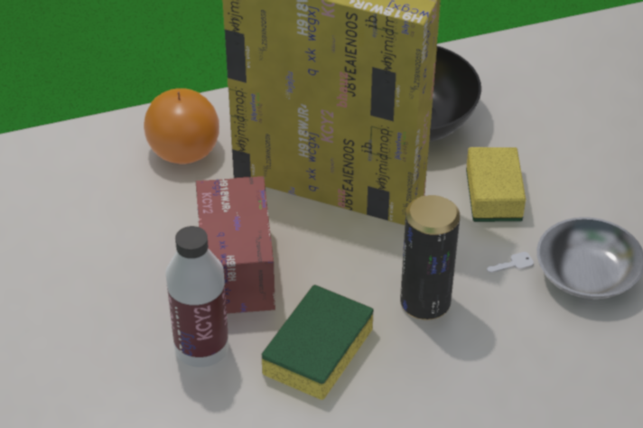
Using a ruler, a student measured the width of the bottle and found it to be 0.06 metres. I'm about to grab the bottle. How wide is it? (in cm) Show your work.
Real size = 6.0 cm (from the question)
No estimate is needed, so the answer is 6.0 cm.
